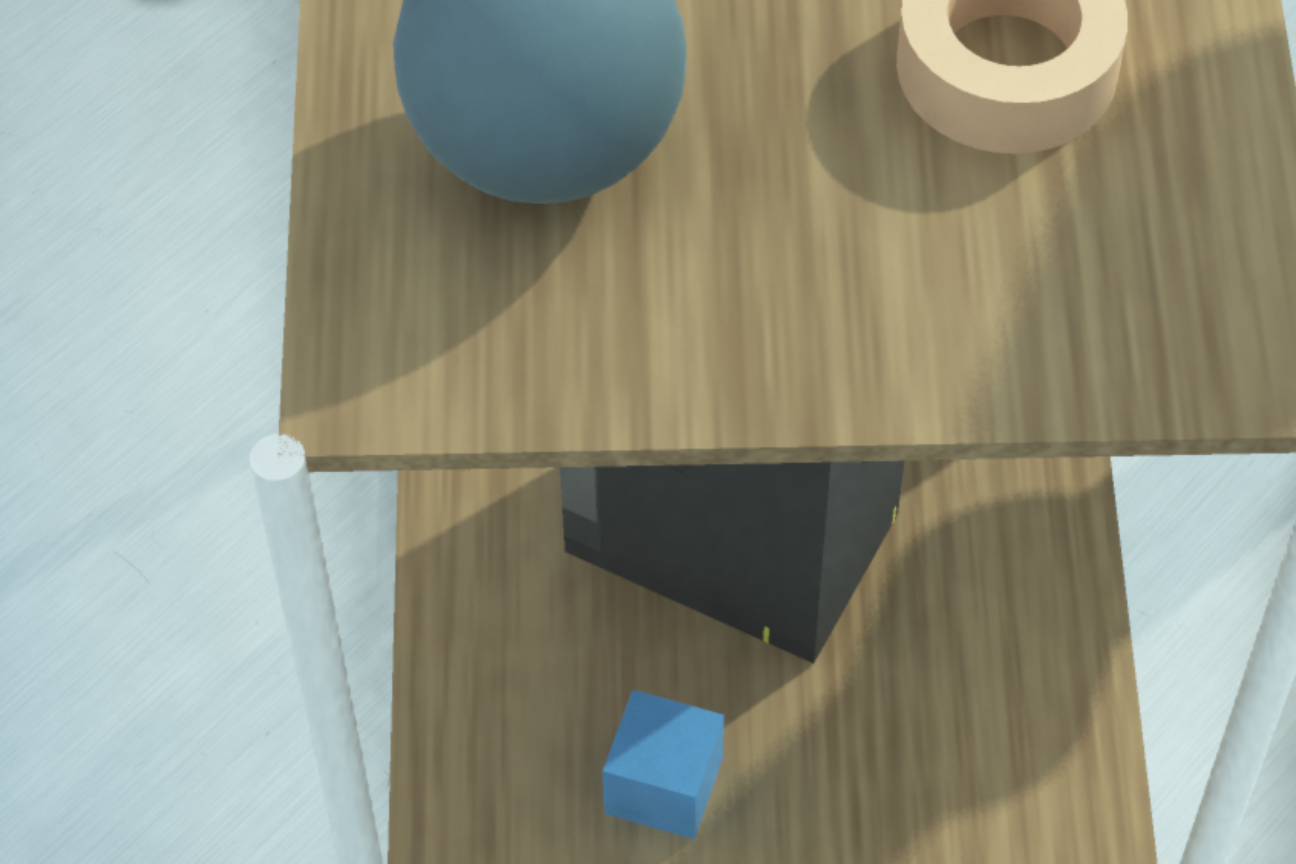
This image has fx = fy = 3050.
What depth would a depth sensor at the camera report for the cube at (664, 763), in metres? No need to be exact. 0.94
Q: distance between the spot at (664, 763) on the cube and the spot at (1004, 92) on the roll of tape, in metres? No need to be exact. 0.3
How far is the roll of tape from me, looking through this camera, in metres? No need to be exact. 0.71
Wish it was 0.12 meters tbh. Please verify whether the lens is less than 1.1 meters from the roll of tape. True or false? True.
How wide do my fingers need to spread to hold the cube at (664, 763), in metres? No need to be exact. 0.03
